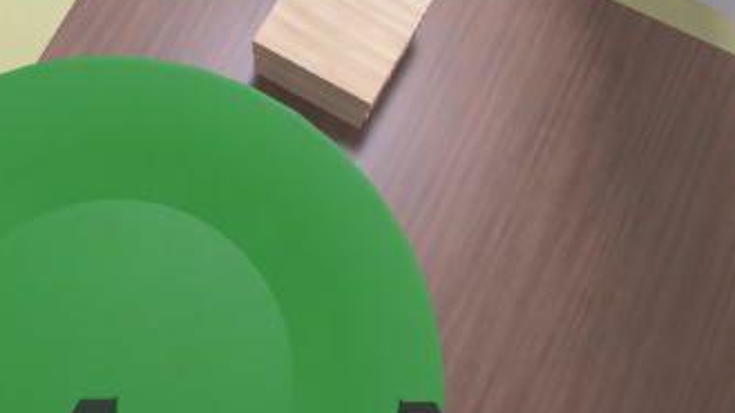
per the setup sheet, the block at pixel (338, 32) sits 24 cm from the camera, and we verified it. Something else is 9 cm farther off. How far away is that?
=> 33 cm.
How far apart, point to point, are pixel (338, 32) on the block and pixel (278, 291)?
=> 9.9 cm.
